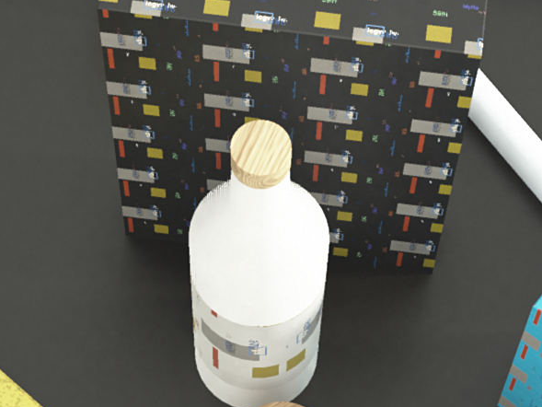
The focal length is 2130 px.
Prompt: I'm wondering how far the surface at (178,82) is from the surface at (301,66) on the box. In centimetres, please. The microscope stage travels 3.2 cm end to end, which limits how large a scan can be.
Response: approx. 7.5 cm

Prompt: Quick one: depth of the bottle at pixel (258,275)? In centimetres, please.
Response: approx. 112.5 cm

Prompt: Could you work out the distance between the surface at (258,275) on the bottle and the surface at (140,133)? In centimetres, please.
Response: approx. 13.4 cm

